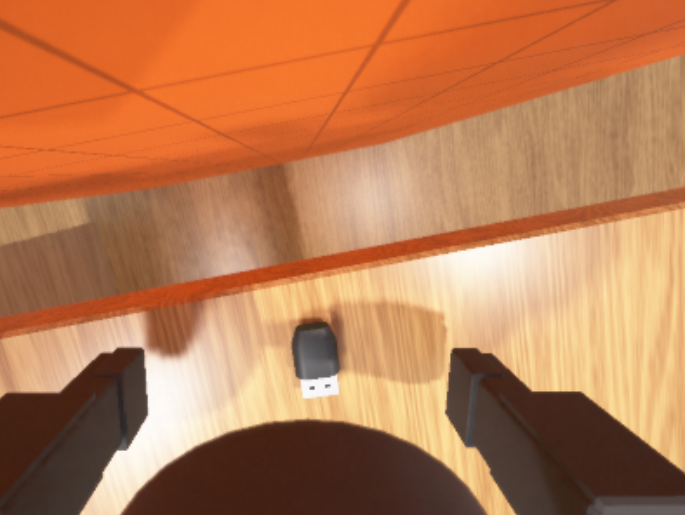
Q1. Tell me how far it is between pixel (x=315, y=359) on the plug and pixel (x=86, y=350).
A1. 8.9 centimeters.

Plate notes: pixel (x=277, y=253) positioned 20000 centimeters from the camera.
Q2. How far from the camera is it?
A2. 20000 centimeters can't be right. It looks like about 94.7 centimeters.

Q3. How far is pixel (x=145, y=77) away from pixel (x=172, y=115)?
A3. 4.1 centimeters.

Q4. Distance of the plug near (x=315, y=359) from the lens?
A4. 14.9 centimeters.

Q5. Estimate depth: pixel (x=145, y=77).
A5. 6.7 centimeters.

